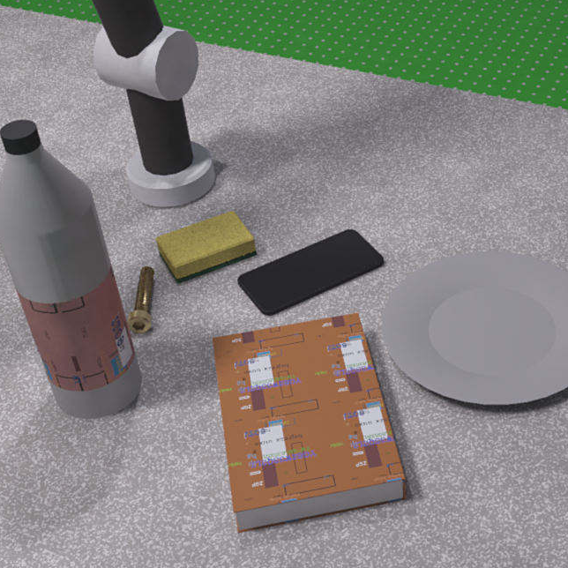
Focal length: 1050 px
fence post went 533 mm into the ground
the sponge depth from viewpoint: 1205 mm
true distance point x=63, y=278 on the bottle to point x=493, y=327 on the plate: 442 mm
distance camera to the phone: 1192 mm
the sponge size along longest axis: 101 mm
